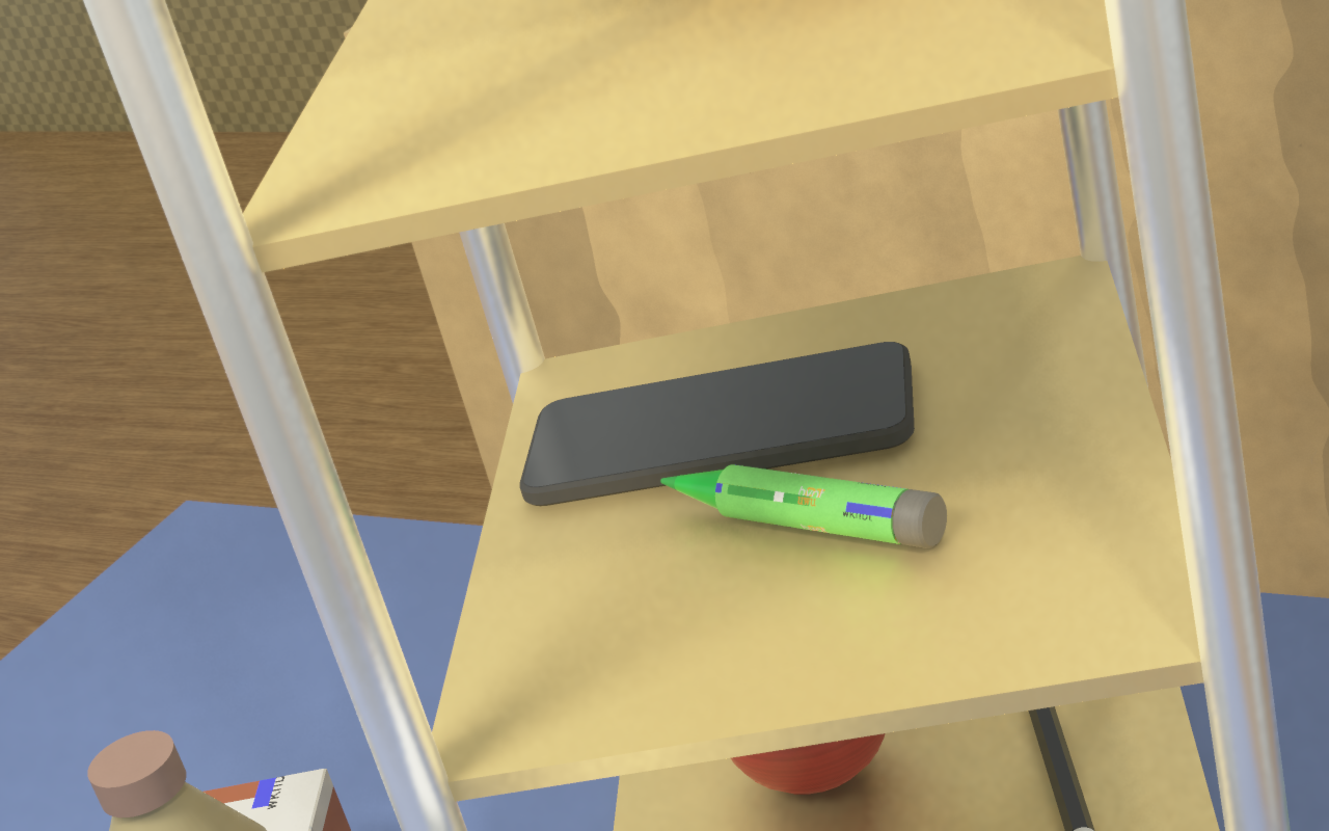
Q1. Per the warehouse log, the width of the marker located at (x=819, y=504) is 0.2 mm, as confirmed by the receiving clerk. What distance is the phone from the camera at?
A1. 763 mm

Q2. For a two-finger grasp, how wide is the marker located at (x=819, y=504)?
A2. It looks closer to 18 mm, so I'd double-check that 0.2 mm.

